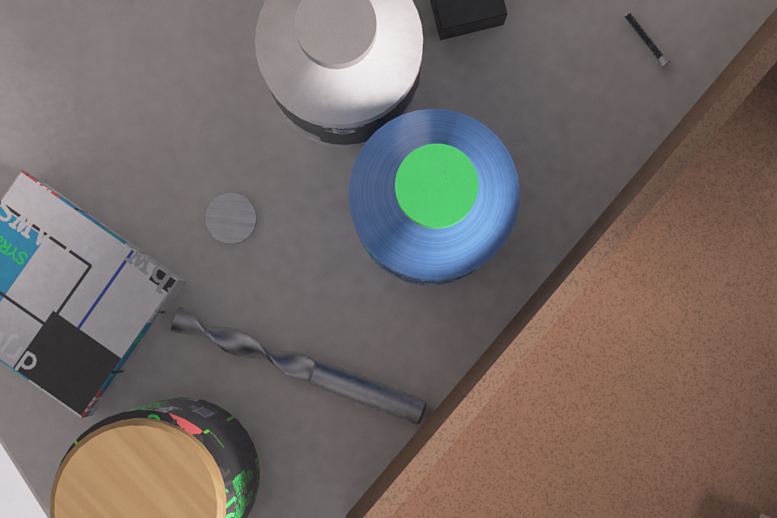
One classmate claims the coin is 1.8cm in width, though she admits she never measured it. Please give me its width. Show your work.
Depth ≈ 80.0 cm
Edges: (212, 236), (248, 200)
Size in pixels = √((248 − 212)² + (236 − 200)²) = 51 px
Focal length ≈ 1840 px
Physical size = depth × size in pixels / focal length = 80.0 × 51 / 1840 = 2.2 cm
